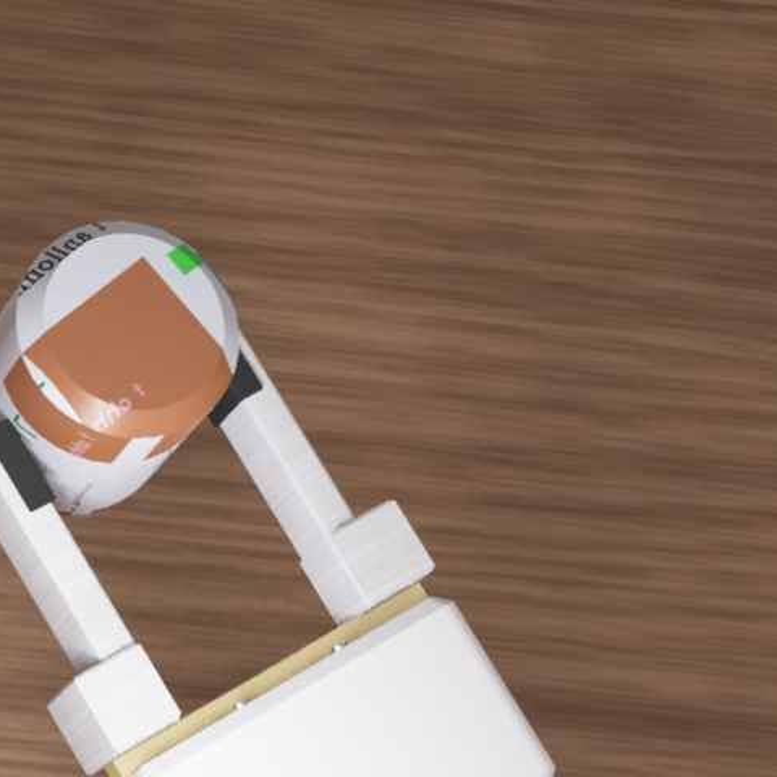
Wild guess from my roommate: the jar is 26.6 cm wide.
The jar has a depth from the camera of 76.9 cm.
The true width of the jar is 6 cm.
